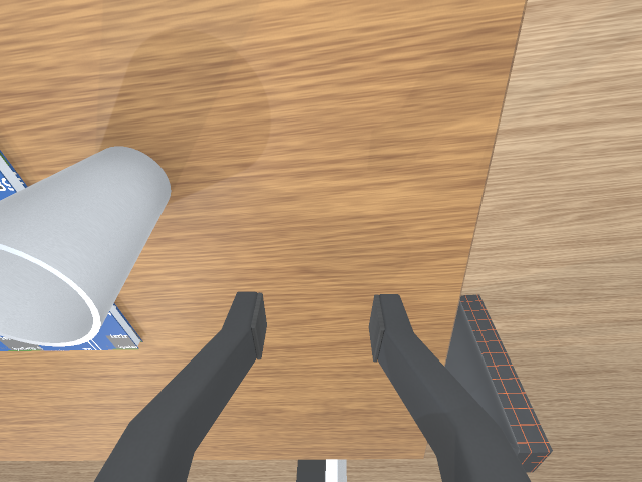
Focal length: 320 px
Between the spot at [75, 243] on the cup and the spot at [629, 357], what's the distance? 2430 millimetres.
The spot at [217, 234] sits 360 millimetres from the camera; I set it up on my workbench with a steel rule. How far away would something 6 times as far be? 2160 millimetres.
